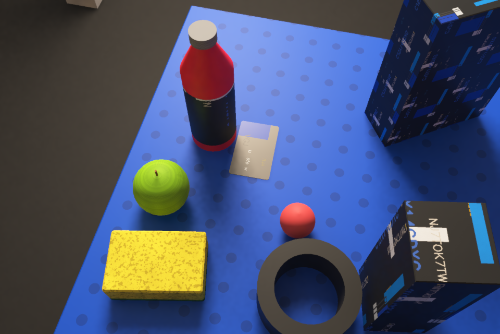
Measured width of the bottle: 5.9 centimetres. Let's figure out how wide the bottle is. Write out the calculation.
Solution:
True span ≈ 5.9 cm (from the question)
Answer: 5.9 cm
